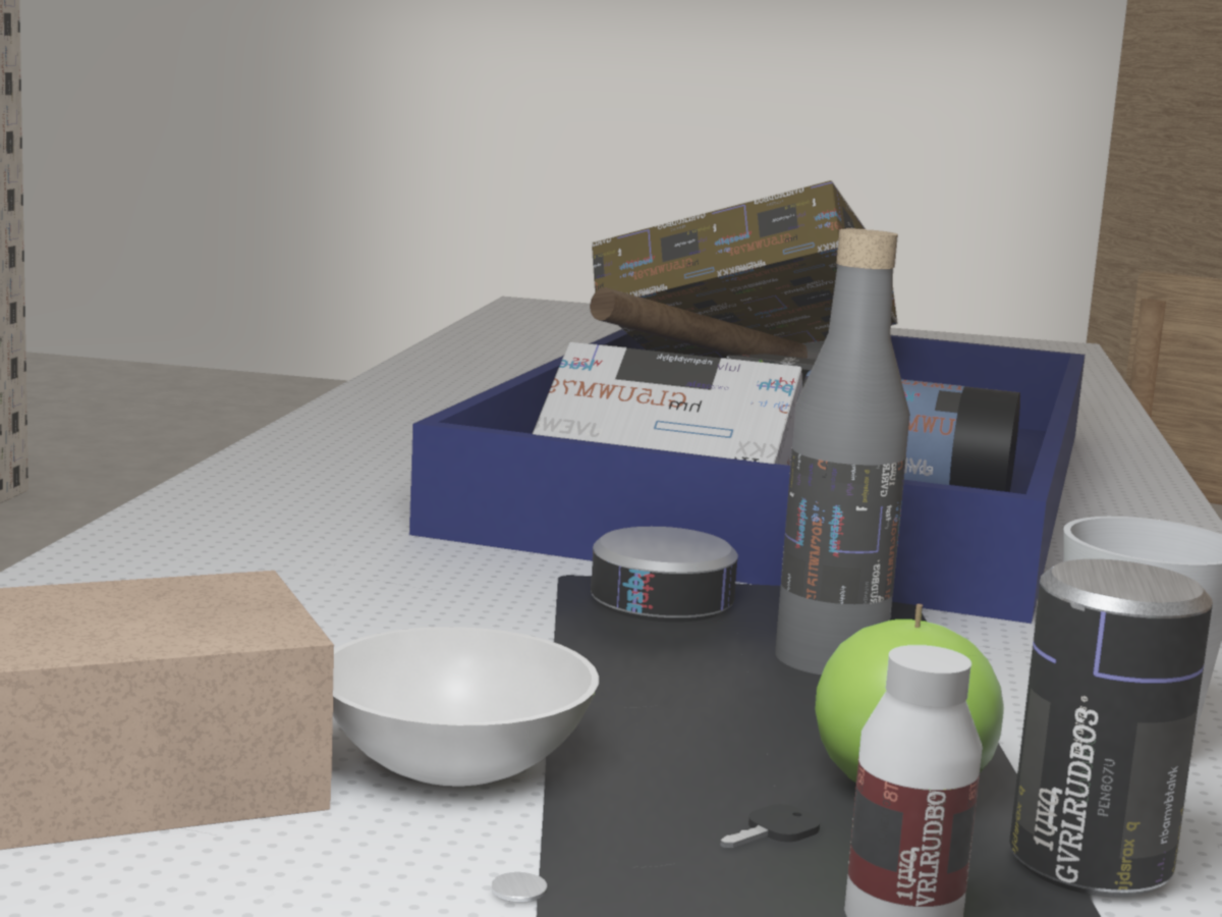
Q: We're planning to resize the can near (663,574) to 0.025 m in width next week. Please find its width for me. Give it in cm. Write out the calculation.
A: Distance ≈ 100.8 cm
Opposite edges: (591, 570), (736, 578)
Apparent size = √((736 − 591)² + (578 − 570)²) = 145 px
Focal length ≈ 1750 px
Physical size = distance × apparent size / focal length = 100.8 × 145 / 1750 = 8.4 cm
